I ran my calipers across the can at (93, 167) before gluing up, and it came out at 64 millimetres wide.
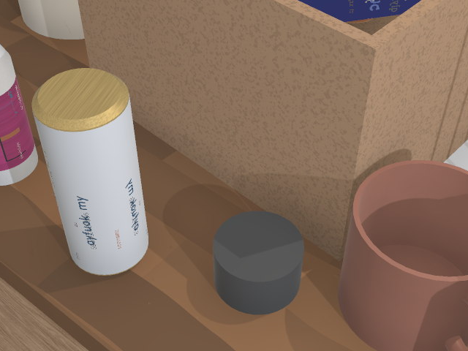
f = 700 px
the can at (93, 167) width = 64 millimetres
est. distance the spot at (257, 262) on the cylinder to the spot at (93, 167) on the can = 143 millimetres
